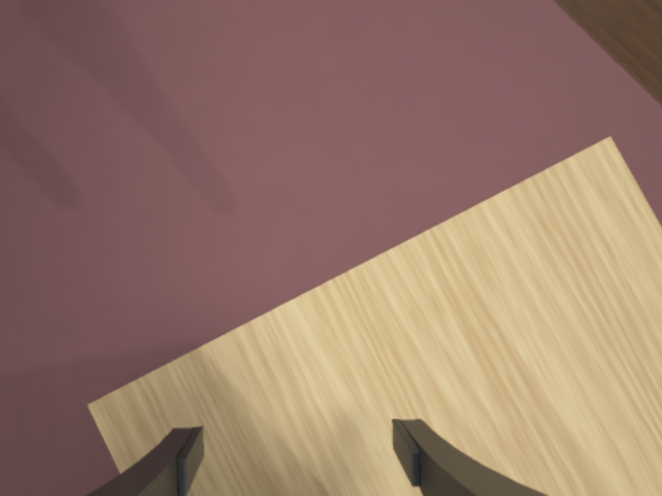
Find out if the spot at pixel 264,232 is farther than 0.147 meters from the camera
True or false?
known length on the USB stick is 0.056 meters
True.
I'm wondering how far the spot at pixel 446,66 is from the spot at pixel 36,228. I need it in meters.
0.186
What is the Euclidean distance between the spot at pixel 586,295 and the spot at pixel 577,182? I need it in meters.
0.046
